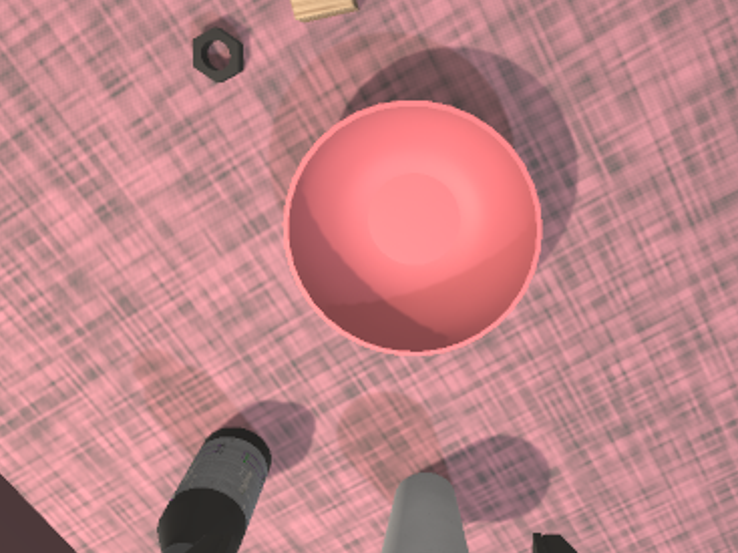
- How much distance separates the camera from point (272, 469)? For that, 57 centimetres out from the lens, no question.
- 57 centimetres
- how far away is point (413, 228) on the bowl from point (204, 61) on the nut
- 17.3 centimetres
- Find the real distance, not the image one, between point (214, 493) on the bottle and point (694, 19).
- 45.1 centimetres
